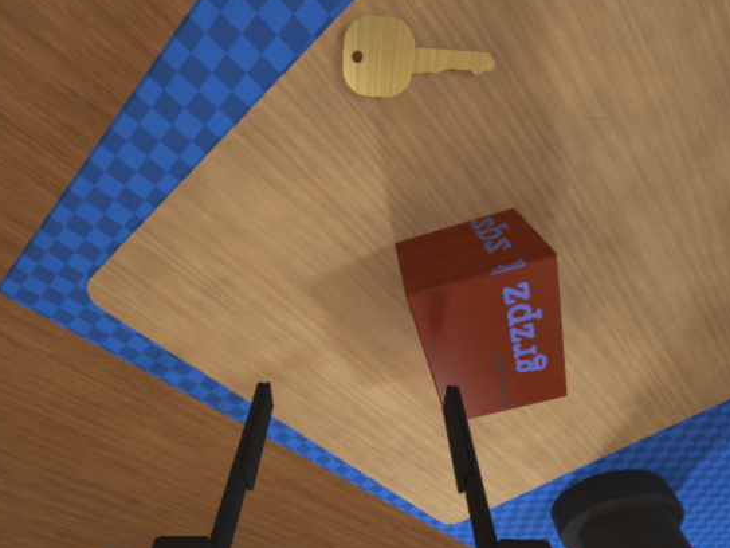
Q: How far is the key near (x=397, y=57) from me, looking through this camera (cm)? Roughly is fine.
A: About 13 centimeters.
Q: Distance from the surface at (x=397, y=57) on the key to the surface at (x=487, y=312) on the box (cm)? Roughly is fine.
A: About 10 centimeters.
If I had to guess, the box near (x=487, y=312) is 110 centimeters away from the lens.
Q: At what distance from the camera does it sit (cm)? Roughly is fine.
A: About 15 centimeters.
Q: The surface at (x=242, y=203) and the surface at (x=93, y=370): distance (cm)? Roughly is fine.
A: About 140 centimeters.
